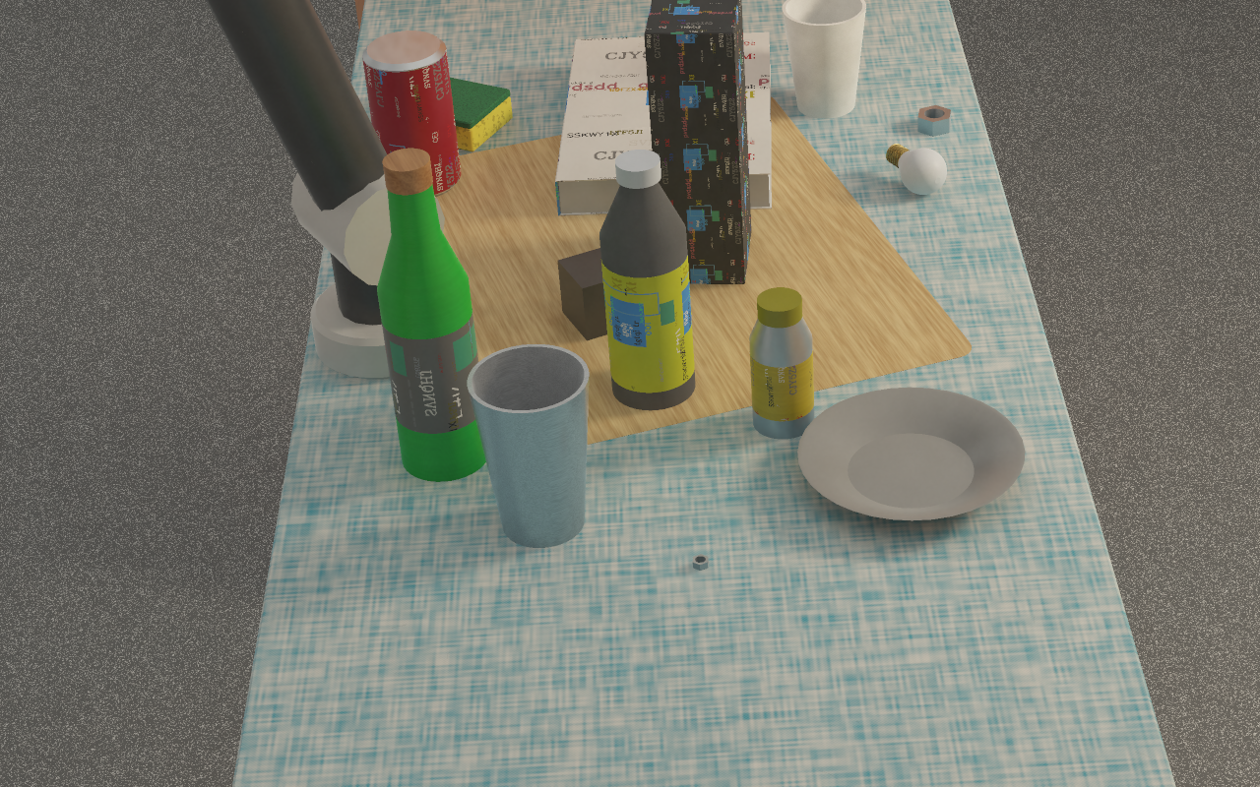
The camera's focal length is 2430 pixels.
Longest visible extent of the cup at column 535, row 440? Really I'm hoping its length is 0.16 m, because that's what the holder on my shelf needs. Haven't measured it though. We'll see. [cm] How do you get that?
Depth ≈ 156.3 cm
Edges: (528, 344), (528, 546)
Size in the image = 546 - 344 = 202 px
Actual size = depth × size in the image / focal length = 156.3 × 202 / 2430 = 13.0 cm
